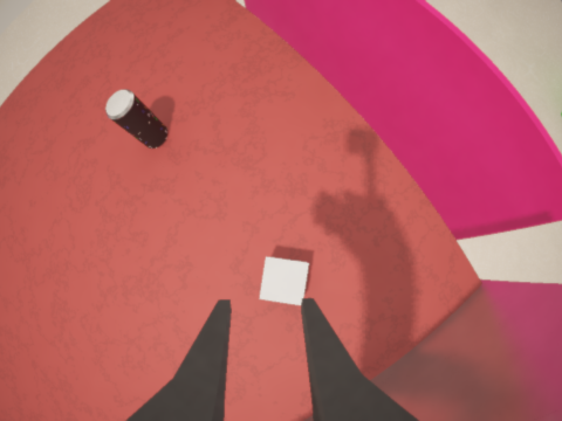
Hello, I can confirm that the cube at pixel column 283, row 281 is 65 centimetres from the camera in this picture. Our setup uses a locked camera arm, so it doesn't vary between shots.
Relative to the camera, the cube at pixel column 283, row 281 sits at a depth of 65 centimetres.
